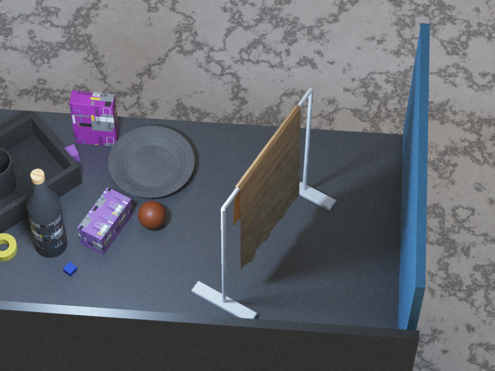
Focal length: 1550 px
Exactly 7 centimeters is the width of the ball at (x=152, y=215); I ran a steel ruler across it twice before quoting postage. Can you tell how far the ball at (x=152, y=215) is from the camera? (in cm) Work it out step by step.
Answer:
Physical size = 7.0 cm (as stated)
Opposite edges: (138, 214), (165, 214)
Apparent size = 165 - 138 = 27 px
Depth = focal length * physical size / apparent size = 1550 * 7.0 / 27 = 401.9 cm
